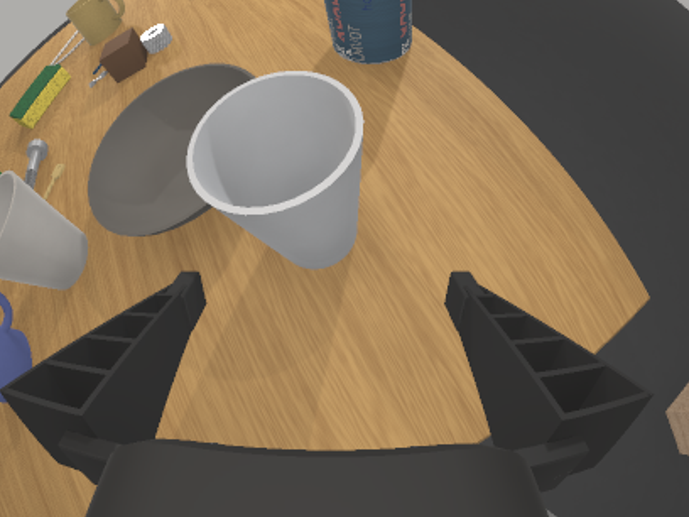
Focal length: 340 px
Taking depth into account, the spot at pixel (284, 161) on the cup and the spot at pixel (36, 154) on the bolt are 36.2cm apart.
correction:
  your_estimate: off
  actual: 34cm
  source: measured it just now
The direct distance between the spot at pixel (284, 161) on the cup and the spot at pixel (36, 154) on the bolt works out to 34cm.
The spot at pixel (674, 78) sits 115.8cm from the camera.
